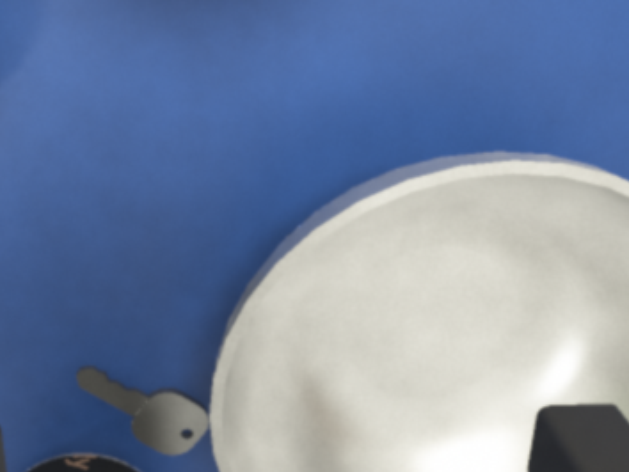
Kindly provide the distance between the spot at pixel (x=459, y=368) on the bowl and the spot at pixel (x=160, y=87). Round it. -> 12 centimetres.
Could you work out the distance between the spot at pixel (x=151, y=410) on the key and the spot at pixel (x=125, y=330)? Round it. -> 3 centimetres.
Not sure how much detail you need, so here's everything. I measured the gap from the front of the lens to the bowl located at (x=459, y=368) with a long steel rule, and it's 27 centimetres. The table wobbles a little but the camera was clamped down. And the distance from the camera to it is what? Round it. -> 27 centimetres.
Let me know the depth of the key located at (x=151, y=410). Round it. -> 26 centimetres.
